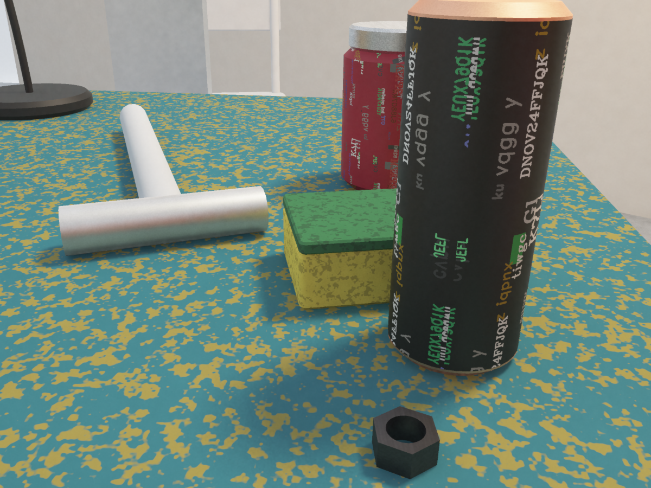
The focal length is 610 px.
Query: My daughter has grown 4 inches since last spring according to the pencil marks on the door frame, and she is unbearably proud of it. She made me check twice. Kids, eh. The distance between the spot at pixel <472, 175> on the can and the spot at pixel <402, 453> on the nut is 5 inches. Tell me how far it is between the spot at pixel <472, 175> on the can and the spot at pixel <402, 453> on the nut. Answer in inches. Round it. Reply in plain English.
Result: That's given as 5 inches.
